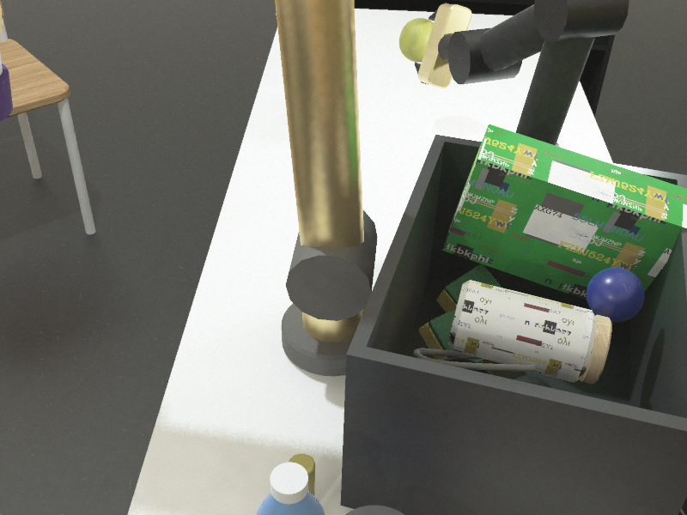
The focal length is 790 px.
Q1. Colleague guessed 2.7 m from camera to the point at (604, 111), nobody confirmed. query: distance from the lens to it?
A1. It's about 2.994 m away.

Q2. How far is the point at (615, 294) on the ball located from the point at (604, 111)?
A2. It's about 2.396 m.

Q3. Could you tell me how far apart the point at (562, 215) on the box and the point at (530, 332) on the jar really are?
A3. Around 0.168 m, point to point.

